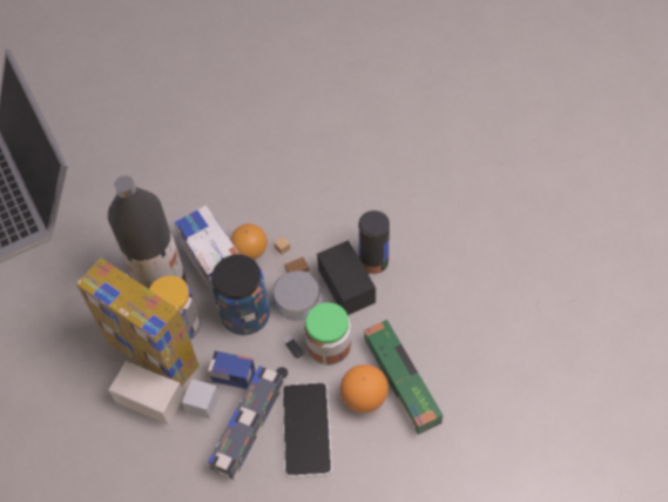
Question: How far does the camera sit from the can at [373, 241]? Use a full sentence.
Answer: The range from the camera to the can at [373, 241] is 1.64 metres.

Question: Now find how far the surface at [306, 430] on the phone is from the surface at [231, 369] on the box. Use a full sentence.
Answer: Between the surface at [231, 369] on the box and the surface at [306, 430] on the phone, the distance is 0.16 metres.

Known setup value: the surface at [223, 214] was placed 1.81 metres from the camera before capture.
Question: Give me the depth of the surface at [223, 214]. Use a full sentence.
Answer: The depth of the surface at [223, 214] is 1.81 metres.

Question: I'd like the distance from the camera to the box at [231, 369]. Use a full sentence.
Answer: The distance from the camera to the box at [231, 369] is 1.59 metres.

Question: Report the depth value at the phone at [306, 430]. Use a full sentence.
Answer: The distance between the lens and the phone at [306, 430] is 1.58 metres.

